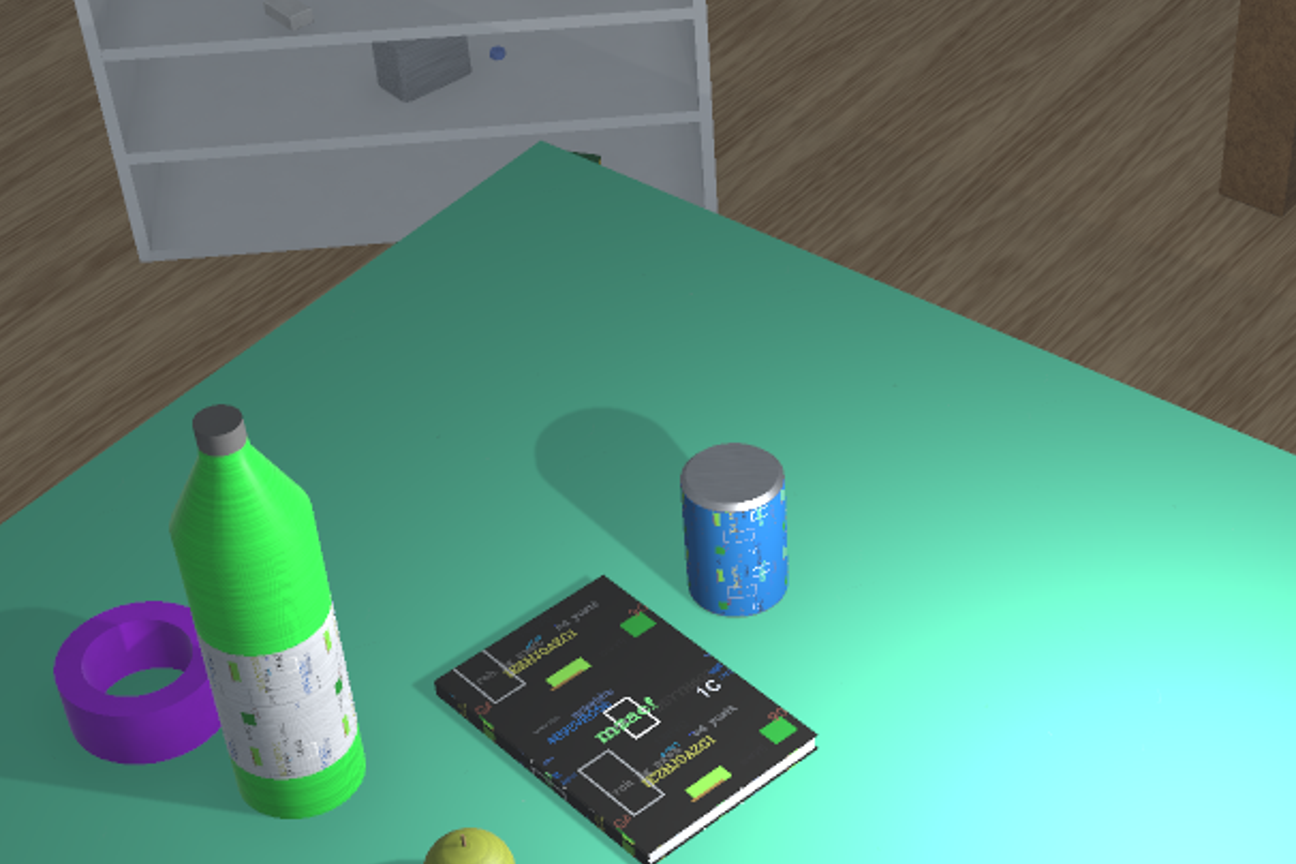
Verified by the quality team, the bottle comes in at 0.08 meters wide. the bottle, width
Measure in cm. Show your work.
Real size = 8.0 cm (your figure)
So the width is 8.0 cm.
